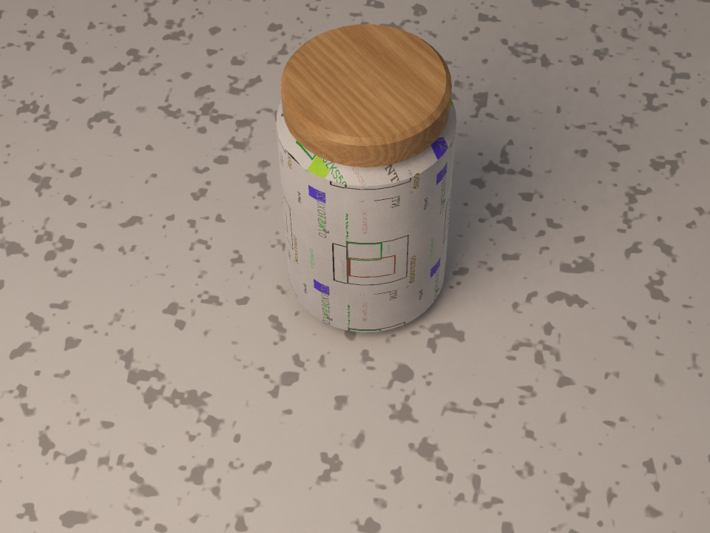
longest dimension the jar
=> Roughly 126 mm.
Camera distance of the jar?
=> Roughly 457 mm.
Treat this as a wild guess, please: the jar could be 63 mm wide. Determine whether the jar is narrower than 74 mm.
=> Yes.
